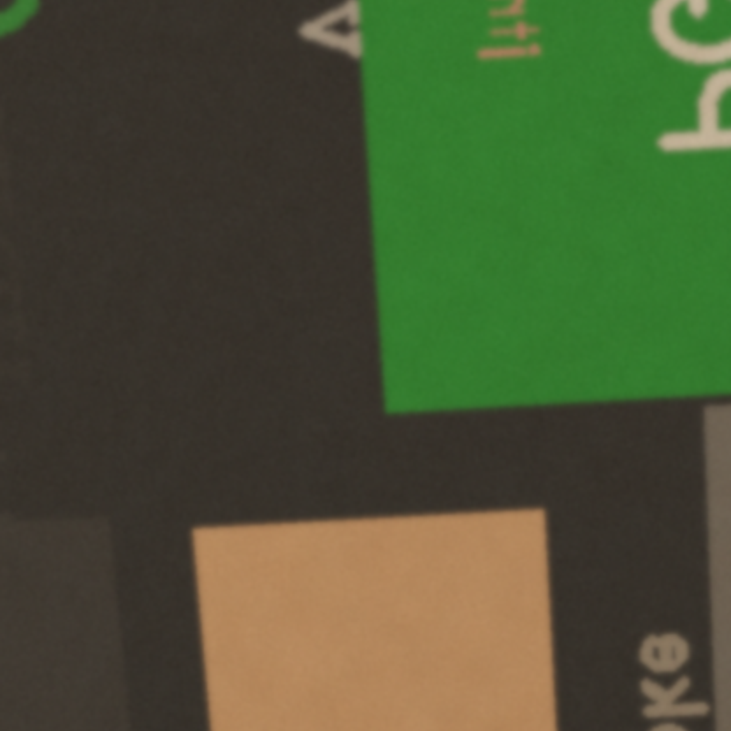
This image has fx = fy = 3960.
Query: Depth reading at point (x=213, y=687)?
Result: 32.1 centimeters
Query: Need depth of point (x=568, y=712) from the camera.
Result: 32.2 centimeters
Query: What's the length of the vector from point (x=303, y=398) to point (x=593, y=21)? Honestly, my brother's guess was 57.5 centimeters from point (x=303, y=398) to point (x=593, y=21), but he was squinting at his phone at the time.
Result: 3.8 centimeters
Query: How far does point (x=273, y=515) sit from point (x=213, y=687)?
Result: 1.6 centimeters
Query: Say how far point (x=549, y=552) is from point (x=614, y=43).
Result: 4.3 centimeters
